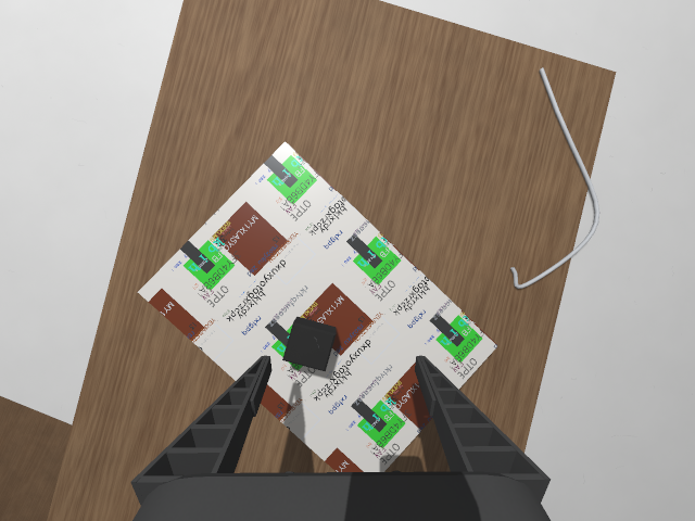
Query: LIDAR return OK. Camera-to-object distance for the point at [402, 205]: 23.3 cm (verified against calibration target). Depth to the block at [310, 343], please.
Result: Depth: 19 cm.
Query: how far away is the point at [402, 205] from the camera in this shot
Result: The stated value is 23.3 cm.
